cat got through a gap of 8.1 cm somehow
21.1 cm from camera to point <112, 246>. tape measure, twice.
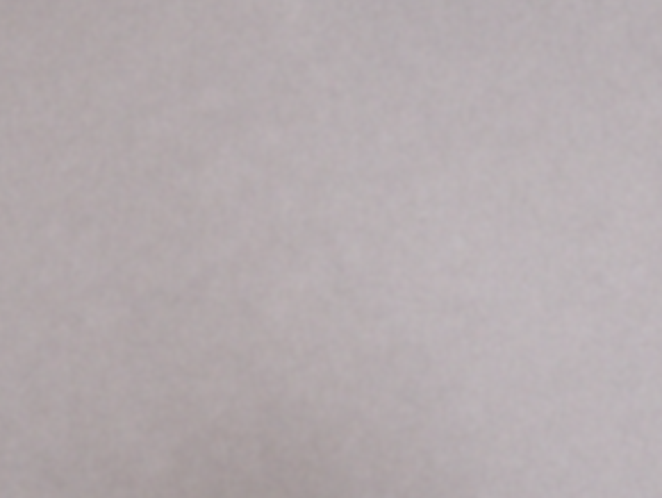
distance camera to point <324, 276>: 21.3 cm
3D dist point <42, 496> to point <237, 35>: 9.7 cm
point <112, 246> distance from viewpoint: 21.1 cm
